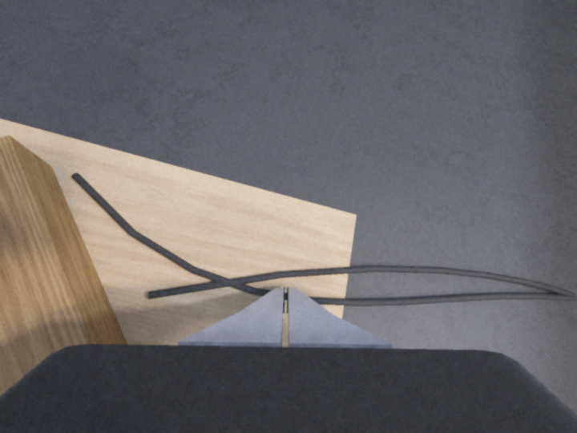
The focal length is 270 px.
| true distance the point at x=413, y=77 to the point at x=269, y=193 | 15.4 centimeters |
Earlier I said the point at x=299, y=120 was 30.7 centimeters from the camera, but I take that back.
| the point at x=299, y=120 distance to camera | 18.2 centimeters |
